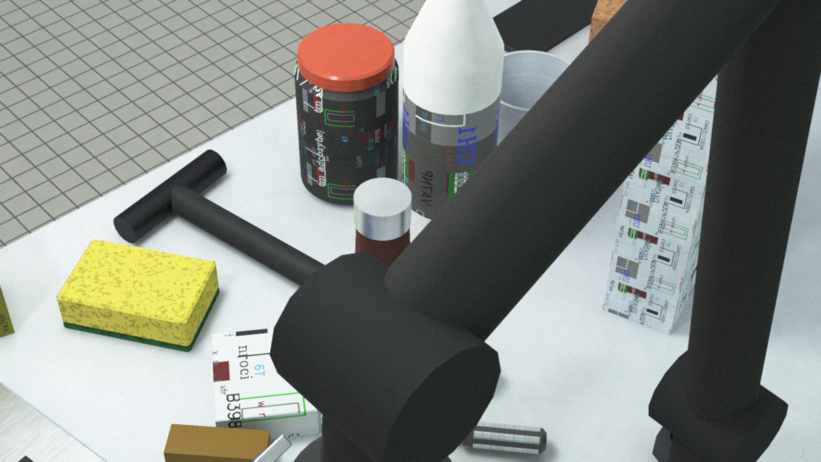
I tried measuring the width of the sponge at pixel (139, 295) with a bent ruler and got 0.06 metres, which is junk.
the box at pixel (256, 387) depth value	0.902 metres
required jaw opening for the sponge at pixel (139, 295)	0.074 metres
